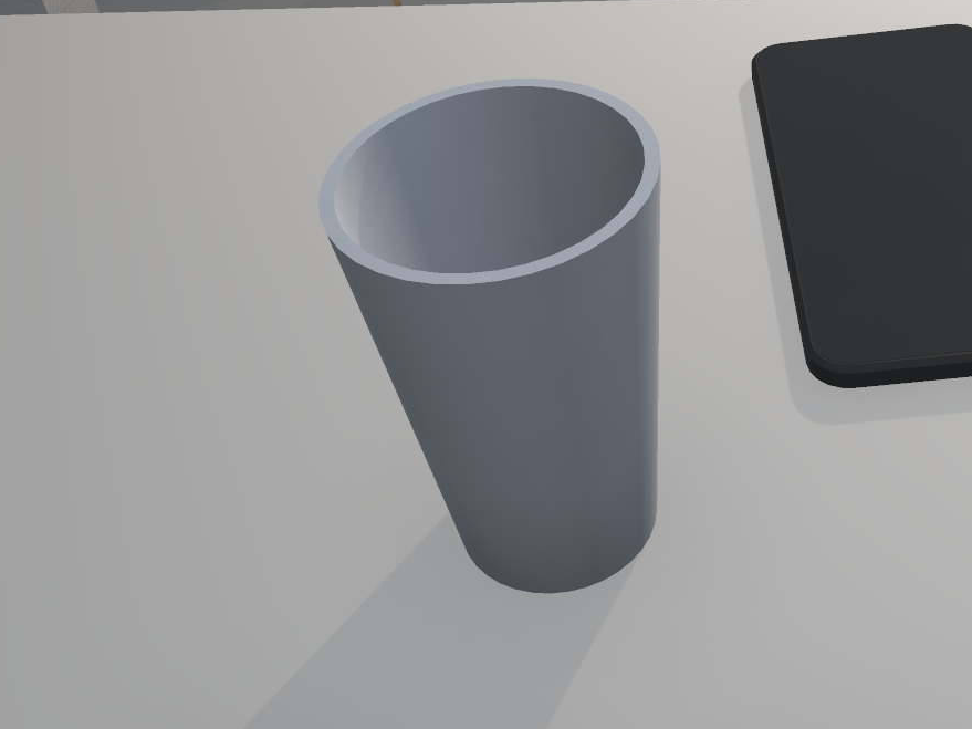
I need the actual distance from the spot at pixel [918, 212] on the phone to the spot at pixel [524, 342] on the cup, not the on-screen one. It's about 6.6 in.
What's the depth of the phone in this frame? Maybe 15.7 in.
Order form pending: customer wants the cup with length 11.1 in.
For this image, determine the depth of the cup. Roughly 10.5 in.
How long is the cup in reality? Maybe 4.3 in.
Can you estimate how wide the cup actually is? 2.2 in
